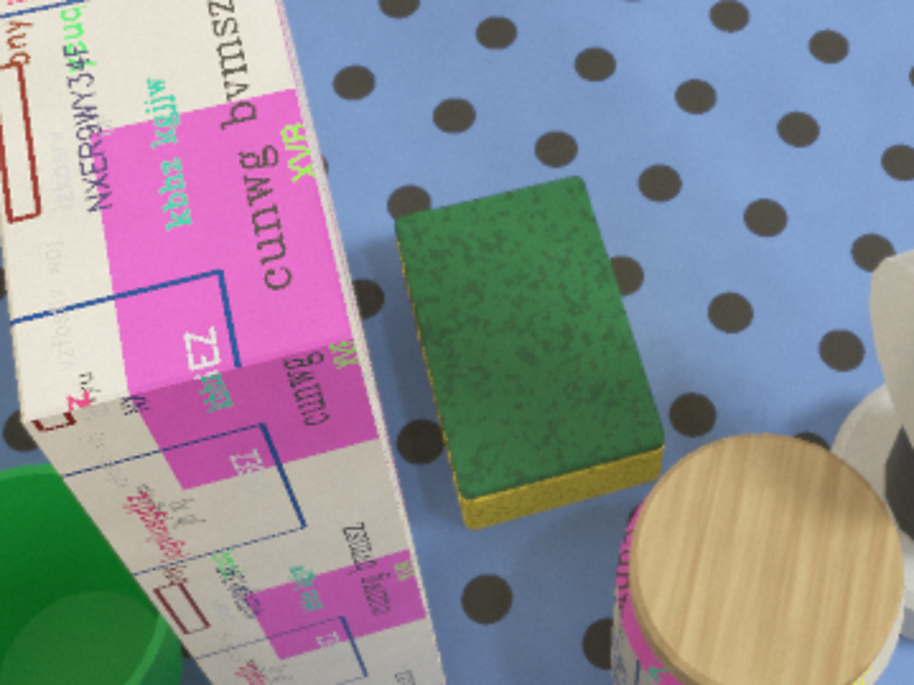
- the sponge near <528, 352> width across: 7.1 centimetres
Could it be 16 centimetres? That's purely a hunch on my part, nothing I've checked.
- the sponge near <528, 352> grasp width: 7.1 centimetres
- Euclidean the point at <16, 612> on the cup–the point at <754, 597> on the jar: 25.2 centimetres
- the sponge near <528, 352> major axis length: 11.2 centimetres
